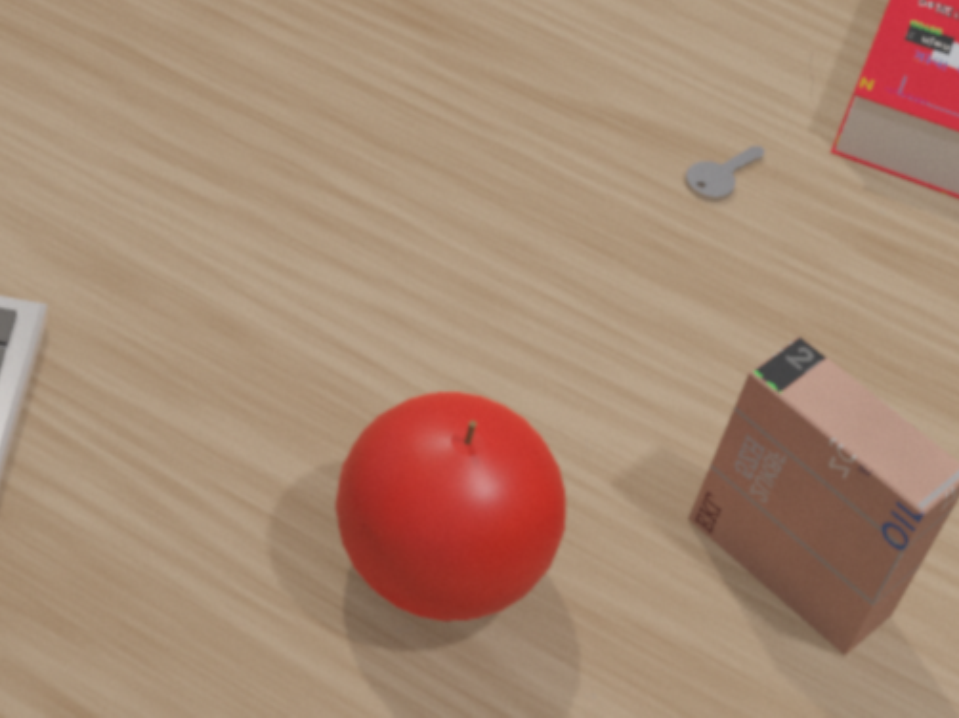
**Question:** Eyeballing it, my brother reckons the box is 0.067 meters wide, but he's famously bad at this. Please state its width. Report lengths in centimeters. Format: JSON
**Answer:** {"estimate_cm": 7.9}

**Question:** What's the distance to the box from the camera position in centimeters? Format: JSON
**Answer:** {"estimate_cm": 72.5}

